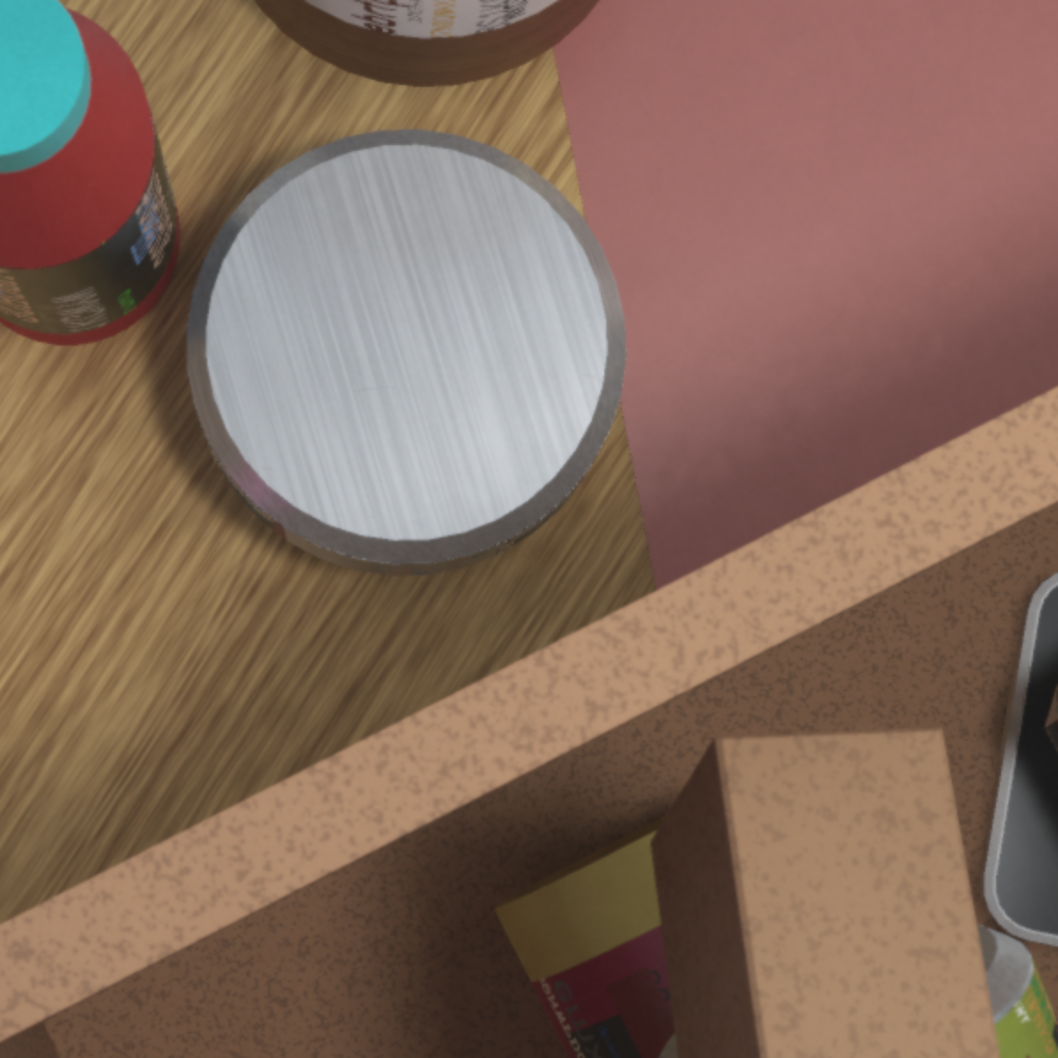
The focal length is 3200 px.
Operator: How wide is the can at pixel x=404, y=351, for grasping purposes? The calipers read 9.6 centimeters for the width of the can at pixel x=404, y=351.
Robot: 9.6 centimeters
